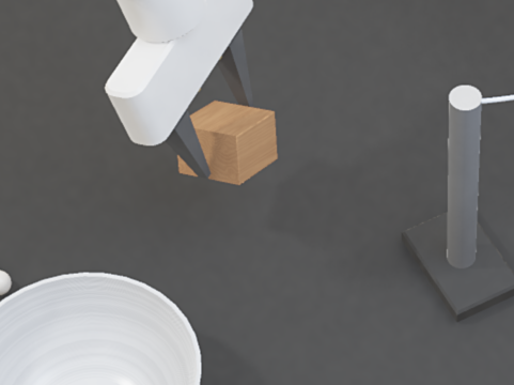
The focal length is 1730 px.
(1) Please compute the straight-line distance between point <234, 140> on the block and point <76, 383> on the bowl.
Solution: 0.22 m.
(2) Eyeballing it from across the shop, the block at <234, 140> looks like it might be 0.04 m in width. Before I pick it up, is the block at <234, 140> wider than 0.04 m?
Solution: Yes.
